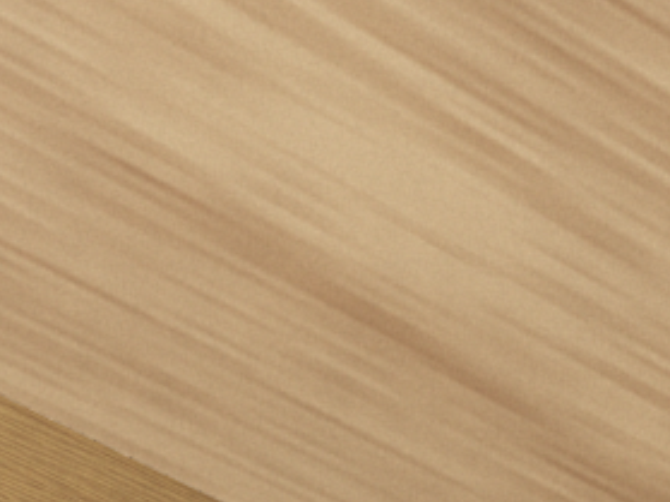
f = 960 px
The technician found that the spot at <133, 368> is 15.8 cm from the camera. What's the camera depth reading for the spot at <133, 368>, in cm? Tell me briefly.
15.8 cm.
